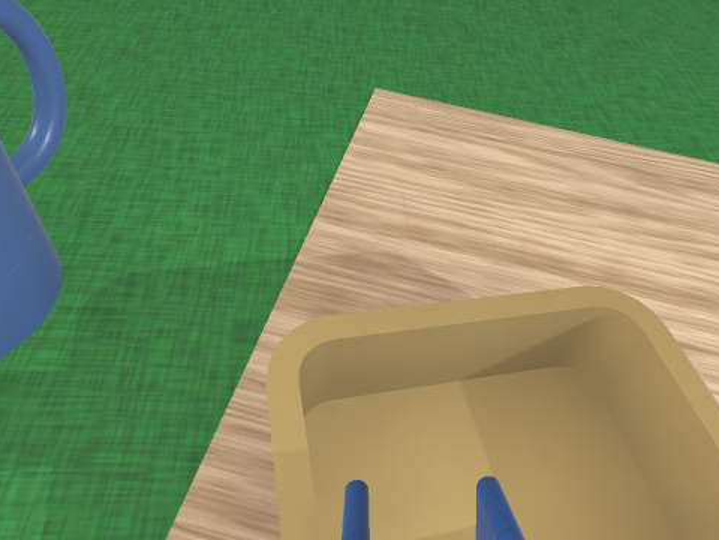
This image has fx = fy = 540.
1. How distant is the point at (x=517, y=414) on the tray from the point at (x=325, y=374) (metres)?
0.06 meters.
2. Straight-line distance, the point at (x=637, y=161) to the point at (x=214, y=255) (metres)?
0.2 meters.
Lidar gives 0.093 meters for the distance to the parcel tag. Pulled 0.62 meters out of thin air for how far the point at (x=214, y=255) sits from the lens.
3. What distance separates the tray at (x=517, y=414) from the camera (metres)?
0.16 meters.
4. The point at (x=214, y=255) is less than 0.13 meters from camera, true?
Nope.
